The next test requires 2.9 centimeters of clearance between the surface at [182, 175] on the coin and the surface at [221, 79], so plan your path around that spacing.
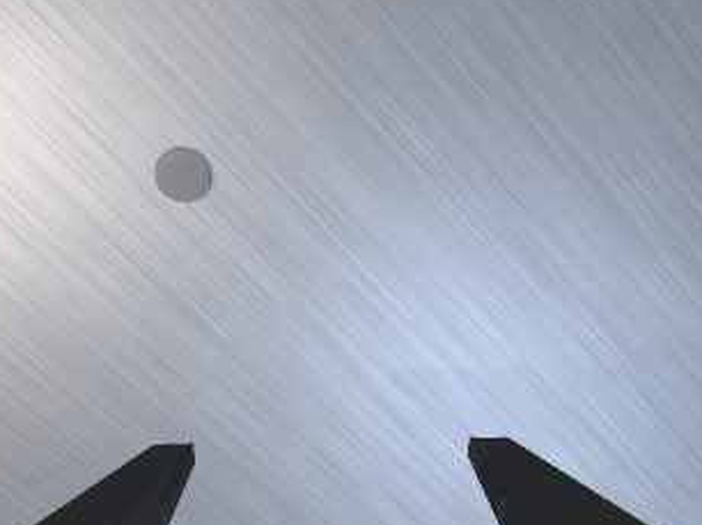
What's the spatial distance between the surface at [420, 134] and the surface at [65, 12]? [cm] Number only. 13.4
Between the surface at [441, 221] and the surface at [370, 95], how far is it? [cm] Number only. 5.5
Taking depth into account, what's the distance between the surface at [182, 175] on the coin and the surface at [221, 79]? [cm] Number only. 3.8
